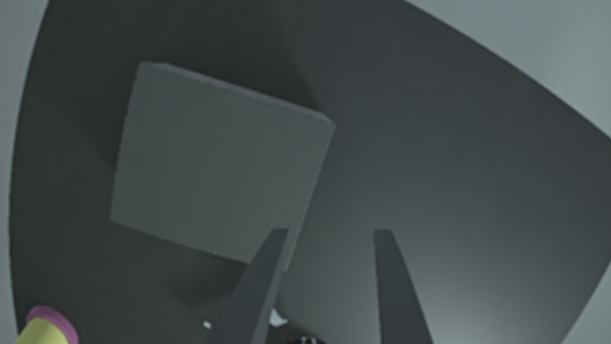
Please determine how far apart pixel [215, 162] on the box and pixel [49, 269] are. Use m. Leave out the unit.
0.341
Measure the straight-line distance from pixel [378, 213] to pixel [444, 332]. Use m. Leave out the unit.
0.258
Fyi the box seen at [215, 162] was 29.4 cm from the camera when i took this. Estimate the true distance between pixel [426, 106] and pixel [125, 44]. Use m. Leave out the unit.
0.347
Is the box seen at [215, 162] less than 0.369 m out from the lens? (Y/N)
Y
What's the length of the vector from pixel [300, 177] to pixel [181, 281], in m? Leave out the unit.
0.232
